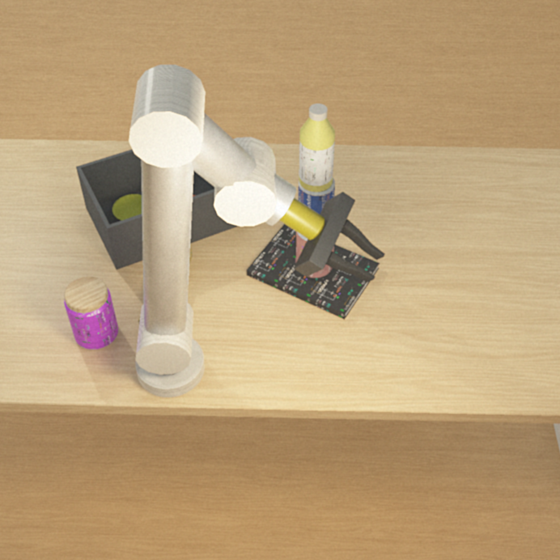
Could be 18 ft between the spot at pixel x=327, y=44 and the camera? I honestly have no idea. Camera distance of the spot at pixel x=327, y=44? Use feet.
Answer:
Roughly 10.7 ft from the viewpoint.
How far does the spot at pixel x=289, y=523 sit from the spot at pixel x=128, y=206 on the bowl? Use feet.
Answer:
Somewhere around 2.7 ft.
